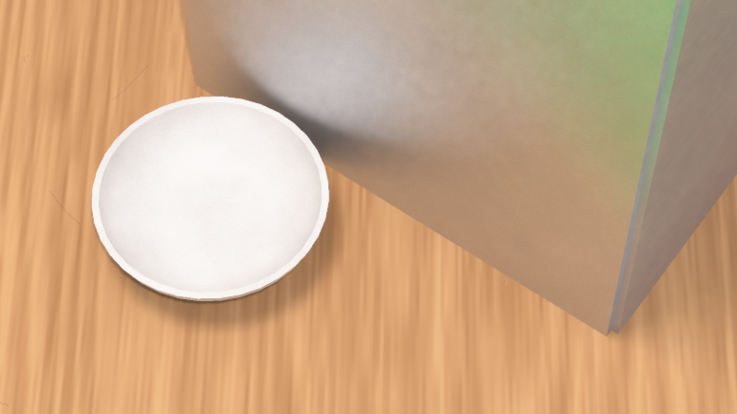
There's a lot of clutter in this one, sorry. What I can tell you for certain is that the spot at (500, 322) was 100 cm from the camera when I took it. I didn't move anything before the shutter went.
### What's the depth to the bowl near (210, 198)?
102.9 cm.

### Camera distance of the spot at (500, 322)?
100 cm.

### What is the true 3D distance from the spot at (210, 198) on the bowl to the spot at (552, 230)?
17.5 cm.

